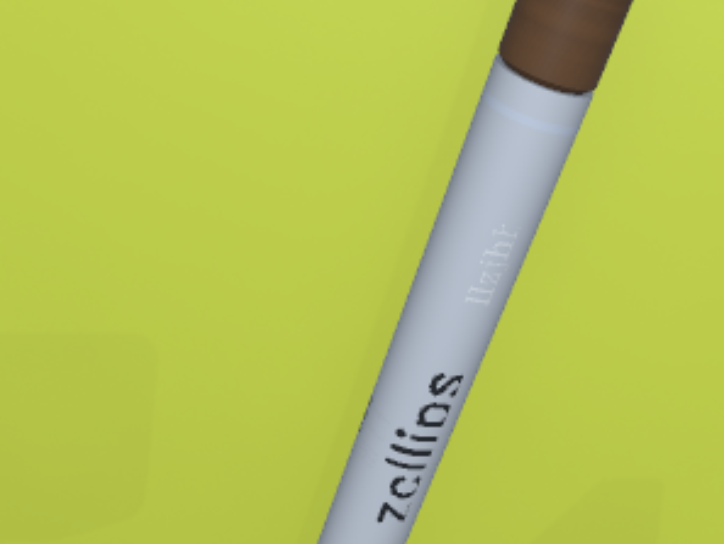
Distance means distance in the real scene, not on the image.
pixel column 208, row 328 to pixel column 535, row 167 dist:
2.5 inches
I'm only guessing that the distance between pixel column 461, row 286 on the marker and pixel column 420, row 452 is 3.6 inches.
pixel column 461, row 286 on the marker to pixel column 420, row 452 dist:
1.2 inches
